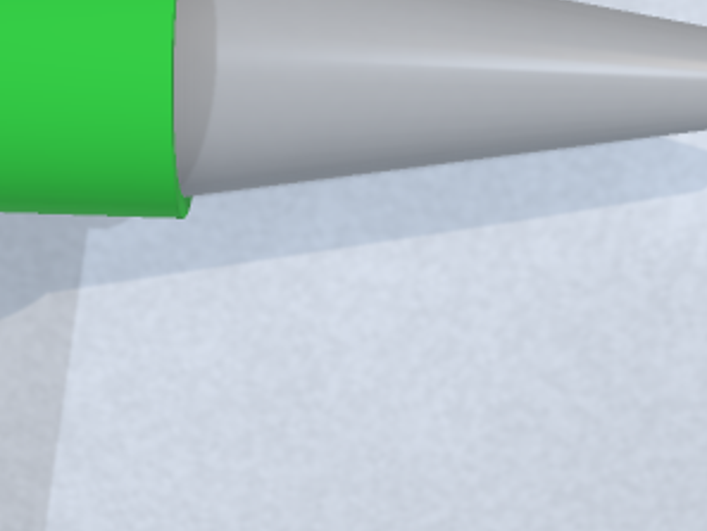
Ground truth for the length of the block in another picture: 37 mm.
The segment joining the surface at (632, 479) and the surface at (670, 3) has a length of 29 mm.
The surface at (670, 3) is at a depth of 94 mm.
